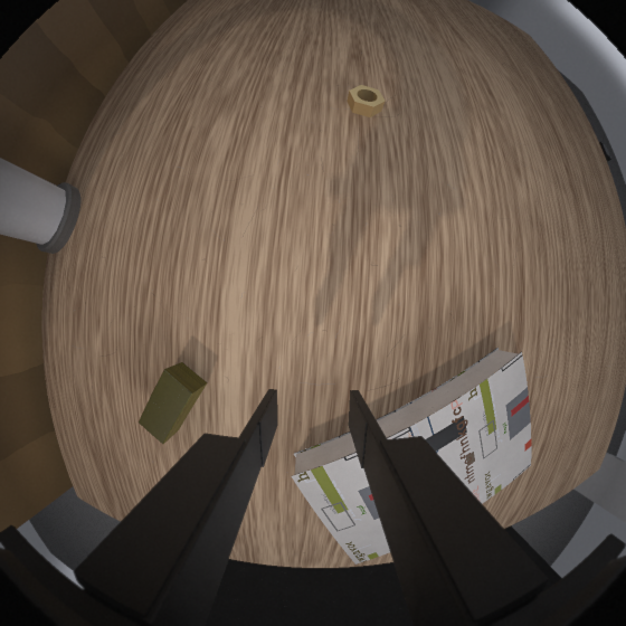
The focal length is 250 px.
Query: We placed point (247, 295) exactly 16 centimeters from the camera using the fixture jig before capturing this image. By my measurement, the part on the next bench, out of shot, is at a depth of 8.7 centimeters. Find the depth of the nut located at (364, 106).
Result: Approximately 15 centimeters
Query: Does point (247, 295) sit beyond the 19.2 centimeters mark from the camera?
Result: No
